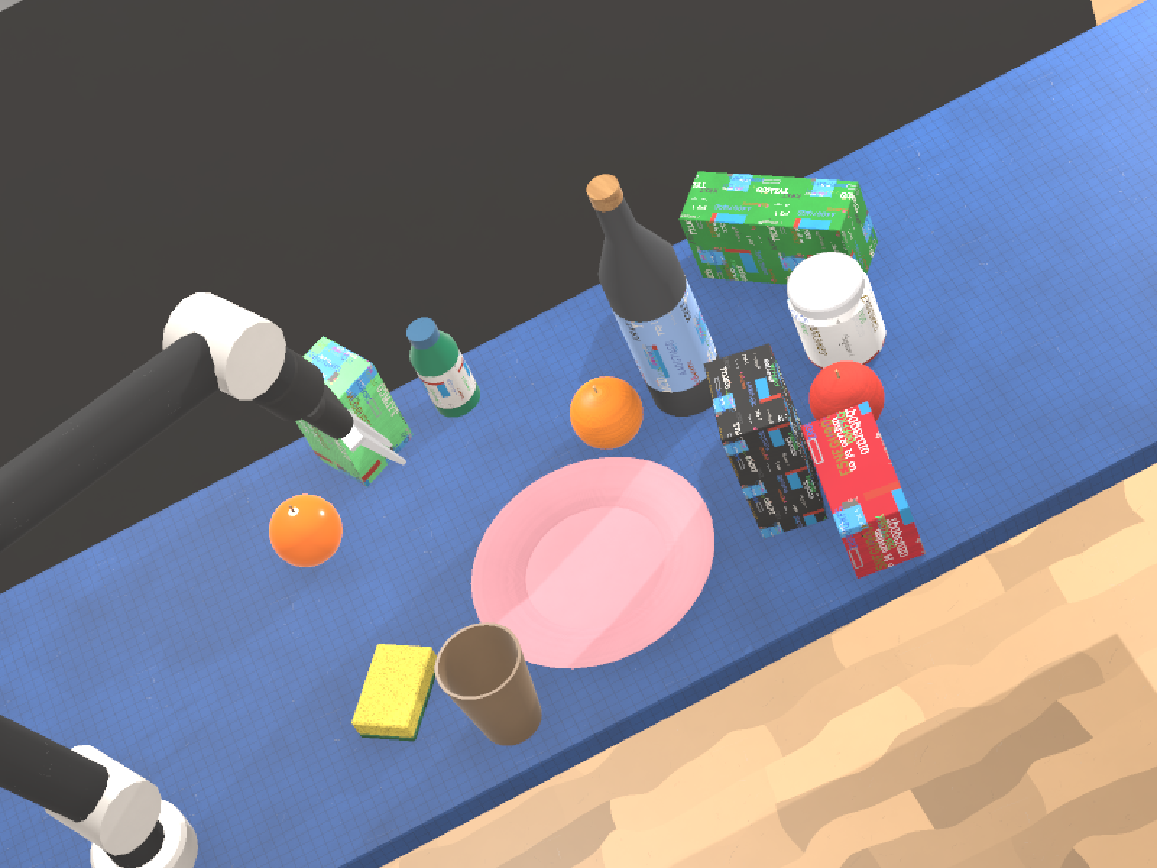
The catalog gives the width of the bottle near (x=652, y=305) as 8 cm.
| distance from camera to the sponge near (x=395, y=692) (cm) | 294 |
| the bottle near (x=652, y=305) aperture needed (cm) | 8 |
